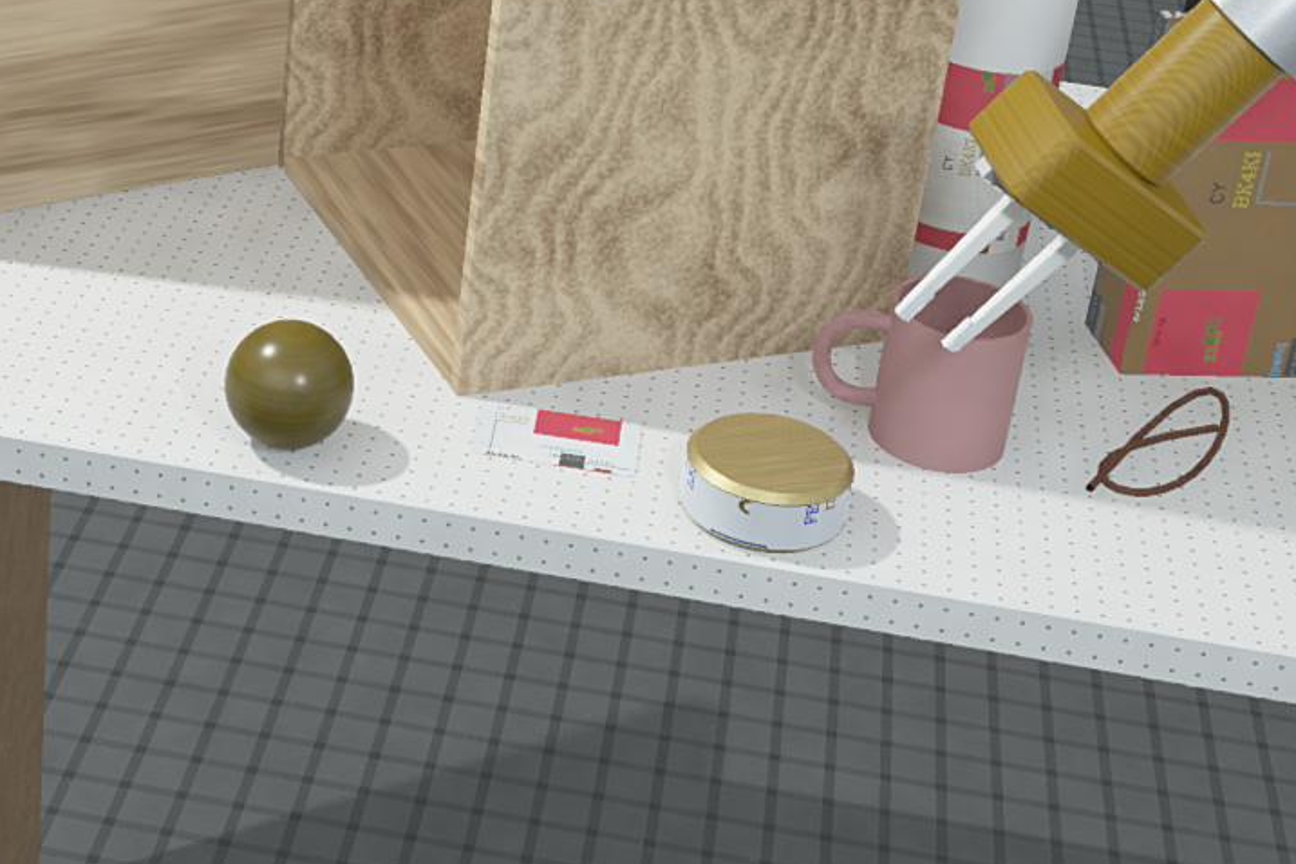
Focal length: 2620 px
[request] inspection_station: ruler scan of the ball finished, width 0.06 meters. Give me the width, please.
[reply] 0.06 meters
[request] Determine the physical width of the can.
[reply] 0.08 meters
